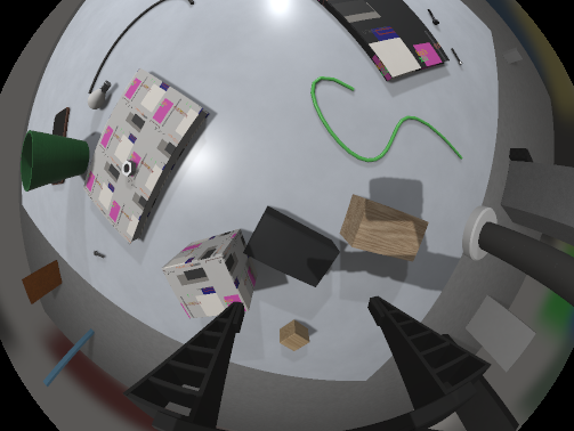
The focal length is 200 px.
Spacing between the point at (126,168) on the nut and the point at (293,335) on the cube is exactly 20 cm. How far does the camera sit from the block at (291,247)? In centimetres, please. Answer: around 12.3 cm
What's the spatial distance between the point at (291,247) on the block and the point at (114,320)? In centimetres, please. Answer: around 178.8 cm
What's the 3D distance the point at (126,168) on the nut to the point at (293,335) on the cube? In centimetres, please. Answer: 20 cm
